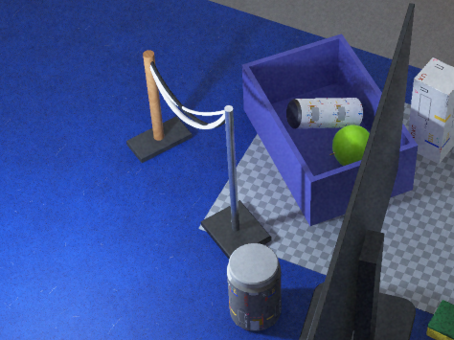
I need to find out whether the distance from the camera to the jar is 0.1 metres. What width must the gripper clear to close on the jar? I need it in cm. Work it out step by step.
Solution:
Distance ≈ 184.2 cm
Edges: (228, 287), (281, 287)
Apparent span = 281 - 228 = 53 px
Focal length ≈ 1190 px
Real span = distance × apparent span / focal length = 184.2 × 53 / 1190 = 8.2 cm
